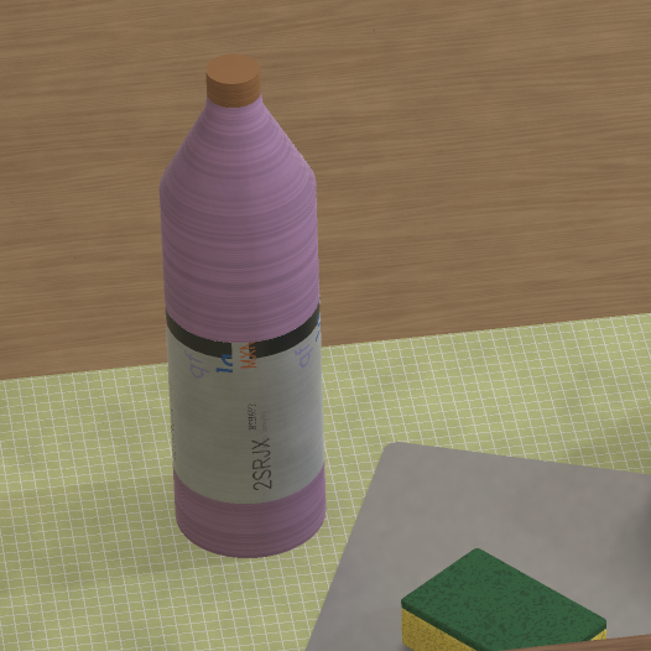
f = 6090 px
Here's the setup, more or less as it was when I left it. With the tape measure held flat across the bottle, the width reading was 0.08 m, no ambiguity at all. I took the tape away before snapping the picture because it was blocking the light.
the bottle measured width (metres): 0.08
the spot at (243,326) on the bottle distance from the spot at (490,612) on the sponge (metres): 0.19
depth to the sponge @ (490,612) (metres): 3.11
